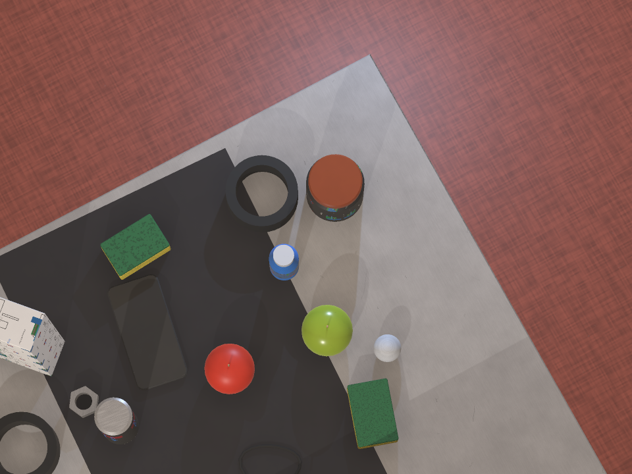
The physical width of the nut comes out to 0.04 m.
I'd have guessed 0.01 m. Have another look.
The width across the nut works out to 0.04 m.
